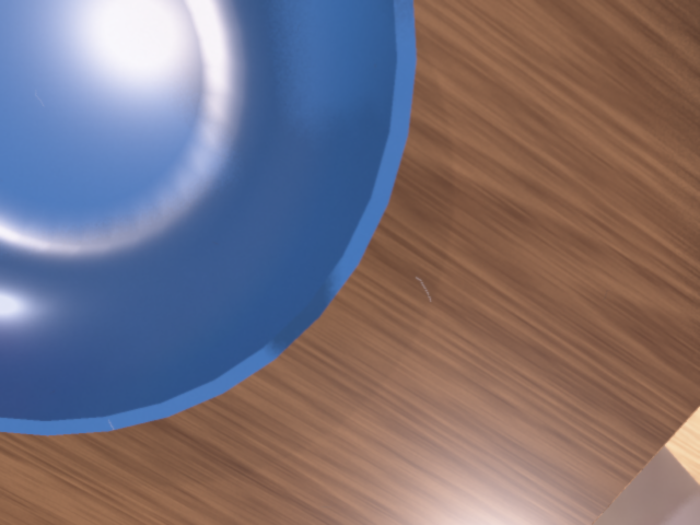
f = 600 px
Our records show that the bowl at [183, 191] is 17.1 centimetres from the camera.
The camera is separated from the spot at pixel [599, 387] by 19.2 centimetres.
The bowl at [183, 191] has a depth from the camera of 17.1 centimetres.
